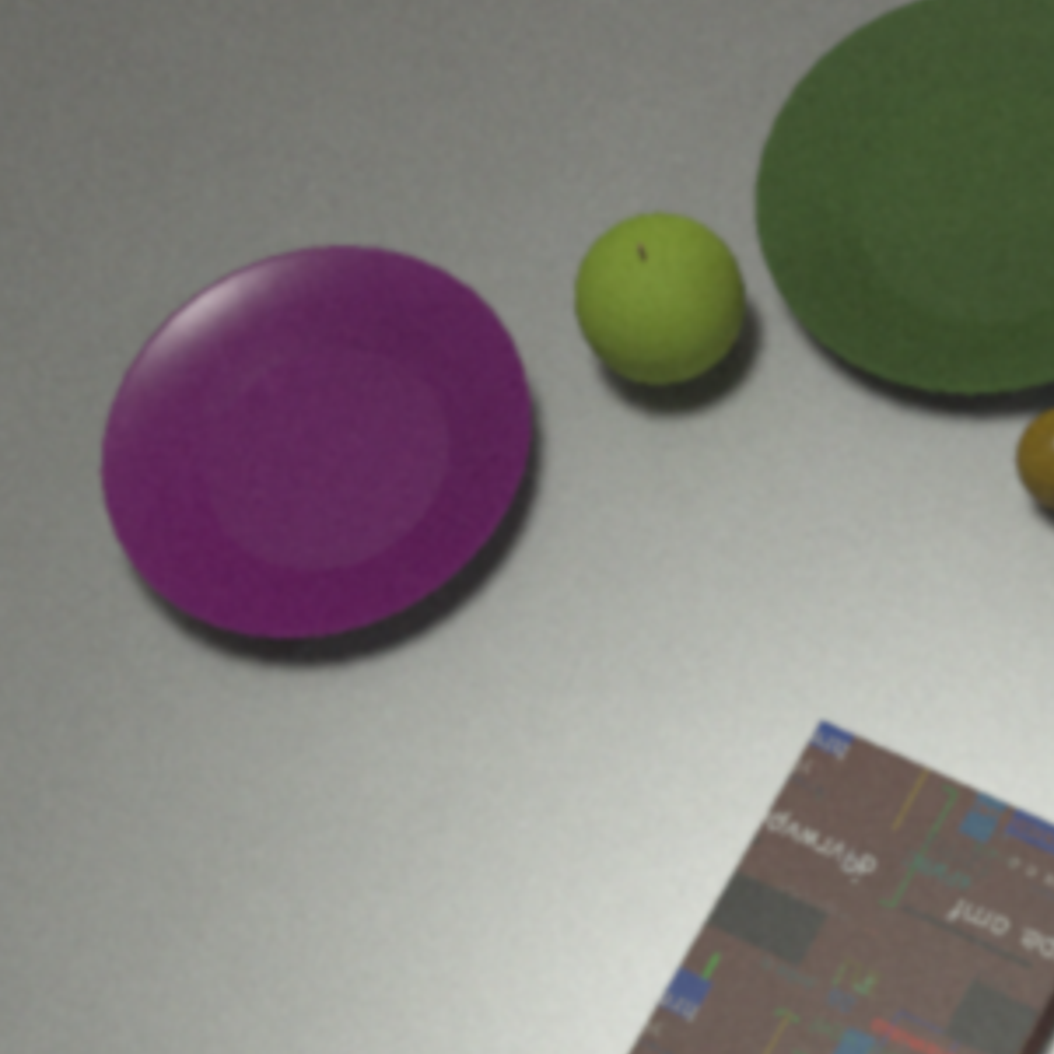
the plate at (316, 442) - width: 0.2 m.
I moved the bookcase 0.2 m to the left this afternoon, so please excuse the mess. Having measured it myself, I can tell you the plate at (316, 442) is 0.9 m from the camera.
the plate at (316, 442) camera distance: 0.9 m.
